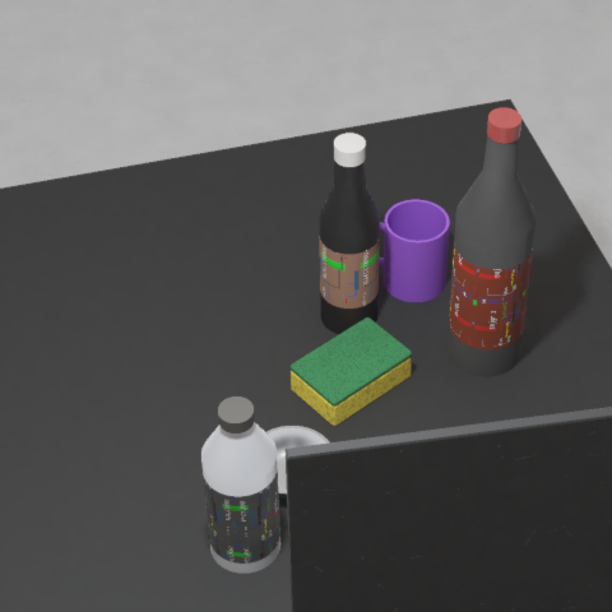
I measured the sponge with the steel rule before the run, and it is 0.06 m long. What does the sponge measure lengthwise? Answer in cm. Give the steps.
True size = 6.0 cm (from the question)
There's nothing to calculate: the length is 6.0 cm.
